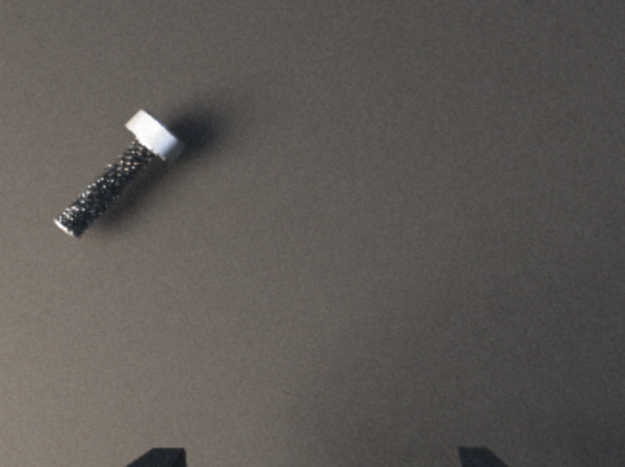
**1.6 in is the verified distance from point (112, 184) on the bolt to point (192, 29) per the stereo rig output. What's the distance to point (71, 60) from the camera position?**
6 in.

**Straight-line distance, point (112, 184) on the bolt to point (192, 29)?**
1.6 in.

